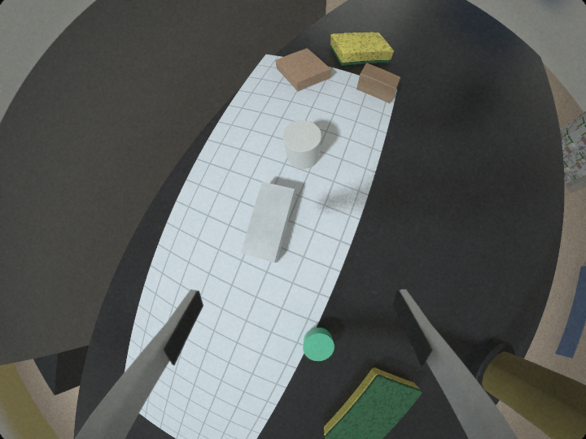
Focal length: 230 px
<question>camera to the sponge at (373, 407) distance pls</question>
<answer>7.2 inches.</answer>
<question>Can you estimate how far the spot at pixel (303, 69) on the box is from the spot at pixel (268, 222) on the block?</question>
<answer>8.9 inches.</answer>
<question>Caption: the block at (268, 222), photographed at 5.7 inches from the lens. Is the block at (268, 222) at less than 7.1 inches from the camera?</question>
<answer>Yes.</answer>
